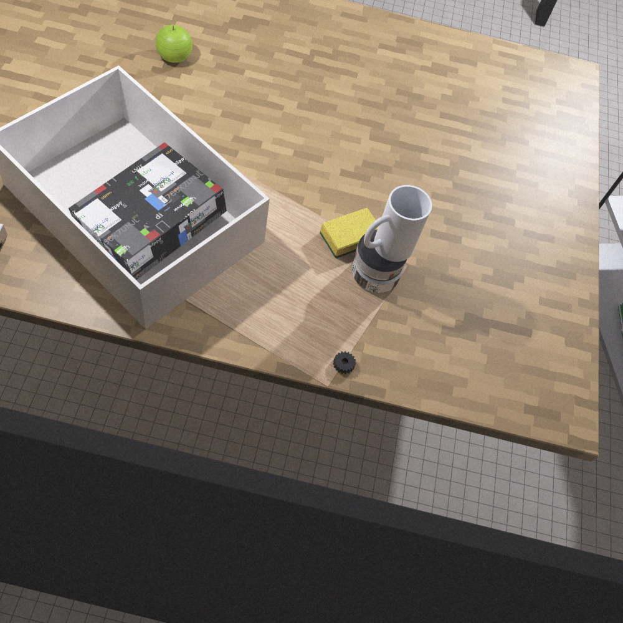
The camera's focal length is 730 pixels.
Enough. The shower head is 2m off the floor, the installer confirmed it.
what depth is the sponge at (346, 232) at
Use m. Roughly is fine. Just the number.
1.26
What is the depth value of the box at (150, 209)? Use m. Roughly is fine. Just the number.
1.16
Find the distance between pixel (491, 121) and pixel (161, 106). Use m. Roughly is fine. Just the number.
0.68
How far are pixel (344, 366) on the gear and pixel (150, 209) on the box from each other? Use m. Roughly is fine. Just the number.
0.4
